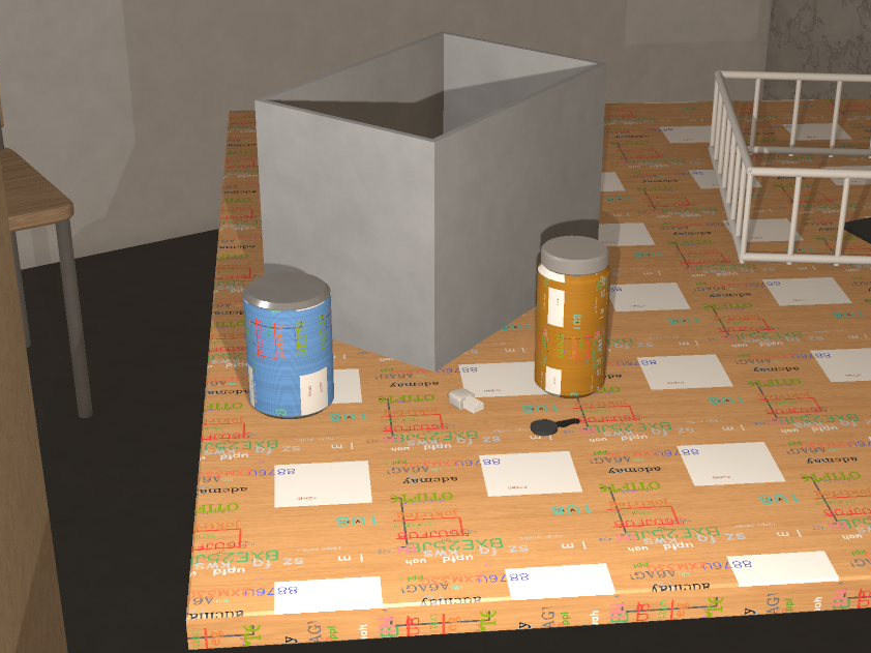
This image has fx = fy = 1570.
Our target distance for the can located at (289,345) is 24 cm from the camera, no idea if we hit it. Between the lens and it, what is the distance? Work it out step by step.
Actual size ≈ 12.6 cm
Opposite edges: (286, 272), (291, 418)
Size in the image = √((291 - 286)² + (418 - 272)²) = 146 px
Distance = focal length × actual size / size in the image = 1570 × 12.6 / 146 = 135.5 cm
